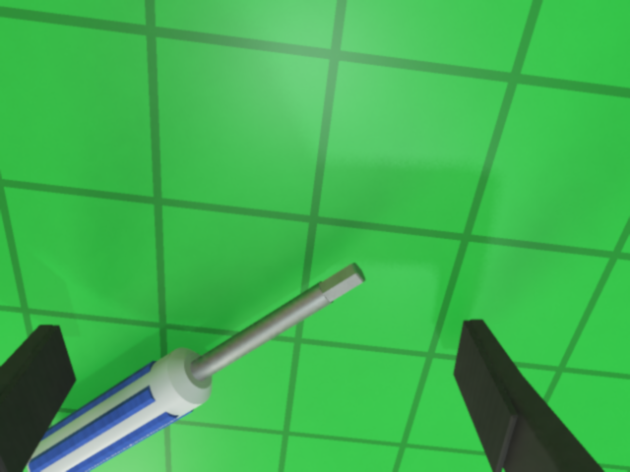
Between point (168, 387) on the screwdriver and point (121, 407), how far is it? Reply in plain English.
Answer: roughly 16 mm
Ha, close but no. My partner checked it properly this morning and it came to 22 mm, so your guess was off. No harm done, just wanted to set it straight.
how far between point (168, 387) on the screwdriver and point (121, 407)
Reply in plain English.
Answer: It comes to 22 mm.
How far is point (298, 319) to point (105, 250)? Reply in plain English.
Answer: I get 73 mm.
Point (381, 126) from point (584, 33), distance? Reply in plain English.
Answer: Straight line: 60 mm.
